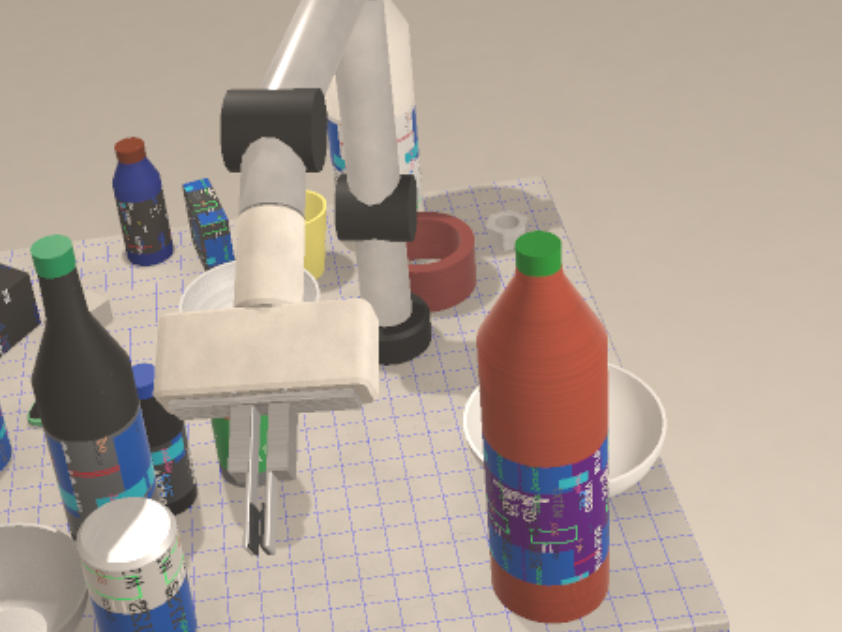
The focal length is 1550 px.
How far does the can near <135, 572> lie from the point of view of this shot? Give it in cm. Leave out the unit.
110.3
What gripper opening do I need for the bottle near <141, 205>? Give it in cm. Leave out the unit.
4.9
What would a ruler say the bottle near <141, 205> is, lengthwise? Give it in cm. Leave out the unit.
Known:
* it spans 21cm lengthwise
21
